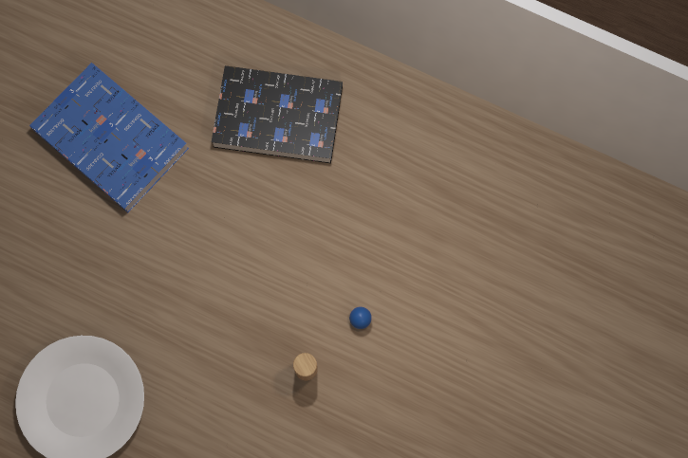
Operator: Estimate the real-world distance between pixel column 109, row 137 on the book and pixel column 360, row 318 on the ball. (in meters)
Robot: 0.57 metres
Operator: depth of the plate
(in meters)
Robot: 1.75 metres
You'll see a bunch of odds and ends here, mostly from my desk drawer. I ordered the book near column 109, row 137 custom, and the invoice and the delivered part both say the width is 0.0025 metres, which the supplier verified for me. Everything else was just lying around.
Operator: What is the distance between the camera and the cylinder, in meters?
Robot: 1.69 metres
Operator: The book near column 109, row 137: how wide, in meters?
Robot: I think there's been a mix-up: it looks like 0.16 metres, not 0.0025 metres.
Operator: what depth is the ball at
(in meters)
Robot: 1.75 metres
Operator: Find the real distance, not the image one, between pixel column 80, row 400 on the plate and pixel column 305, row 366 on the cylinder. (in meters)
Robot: 0.41 metres
